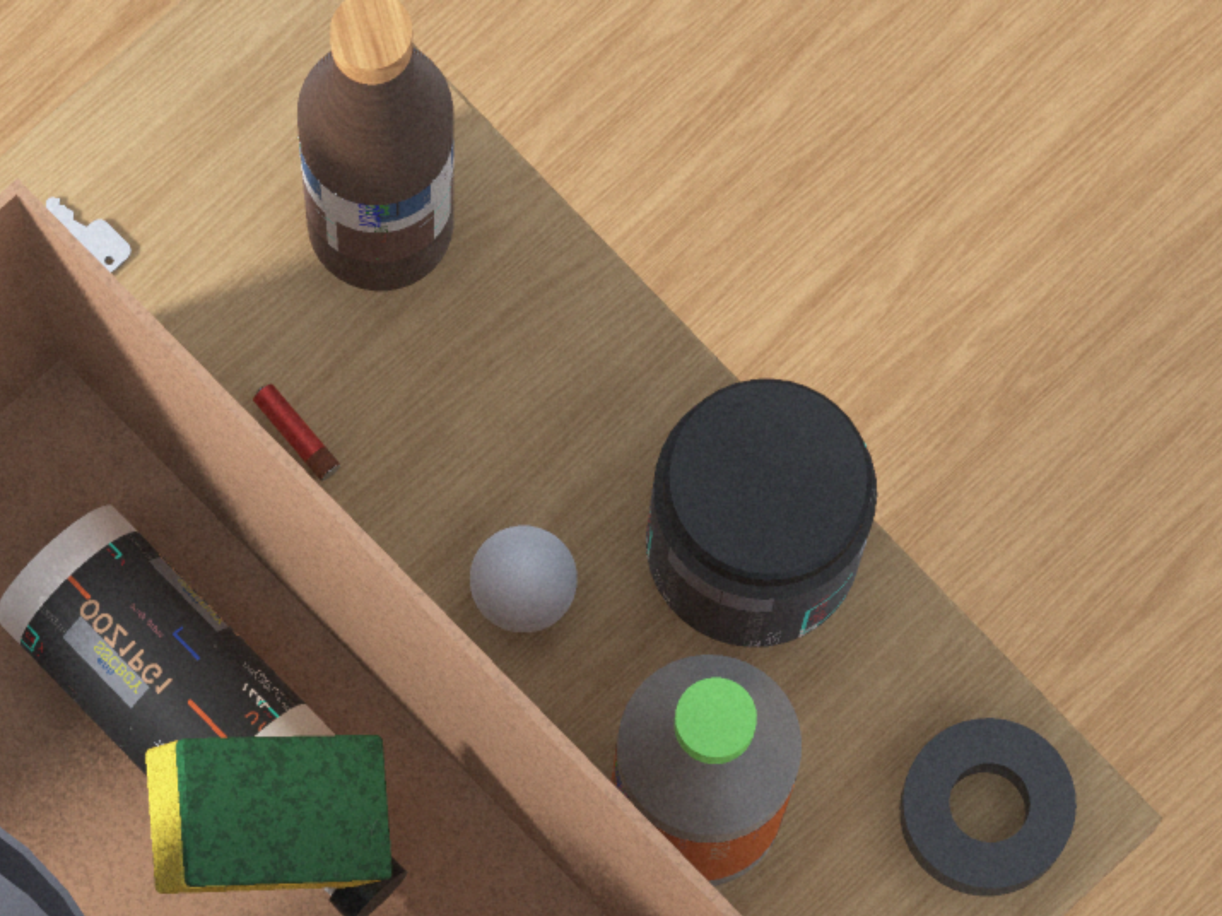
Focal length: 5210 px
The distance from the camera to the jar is 2 m.
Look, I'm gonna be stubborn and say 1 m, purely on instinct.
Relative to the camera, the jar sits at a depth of 2 m.
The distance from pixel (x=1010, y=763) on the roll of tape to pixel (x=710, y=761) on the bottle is 0.2 m.
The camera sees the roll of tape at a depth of 2.1 m.
